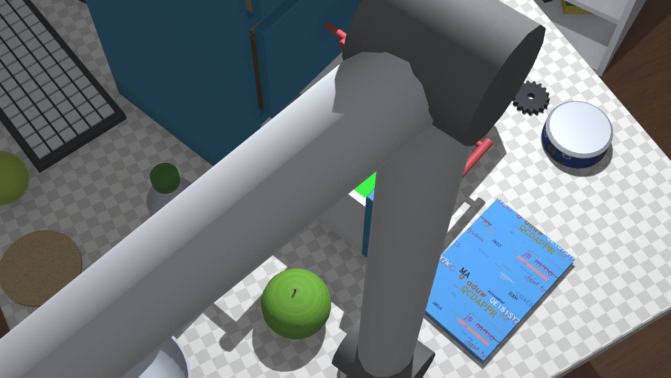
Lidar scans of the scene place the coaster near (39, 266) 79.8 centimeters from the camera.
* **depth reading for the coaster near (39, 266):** 79.8 centimeters
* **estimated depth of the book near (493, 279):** 78.9 centimeters
